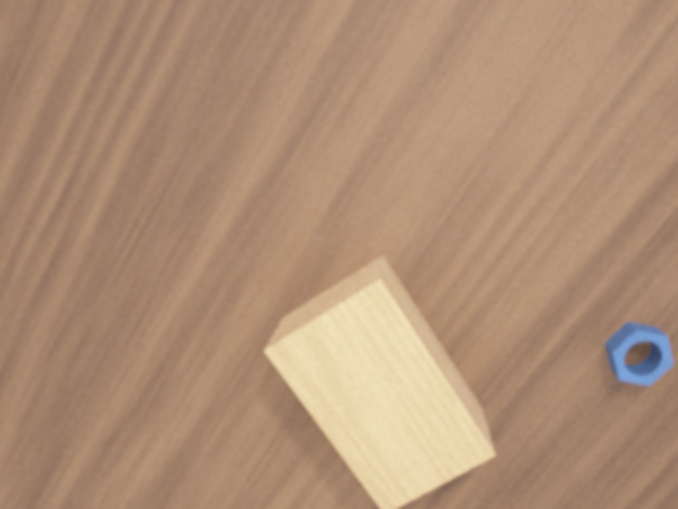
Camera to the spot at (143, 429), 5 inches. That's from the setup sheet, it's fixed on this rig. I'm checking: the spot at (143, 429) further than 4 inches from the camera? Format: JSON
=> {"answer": true}
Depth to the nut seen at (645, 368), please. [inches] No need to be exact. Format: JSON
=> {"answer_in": 4}
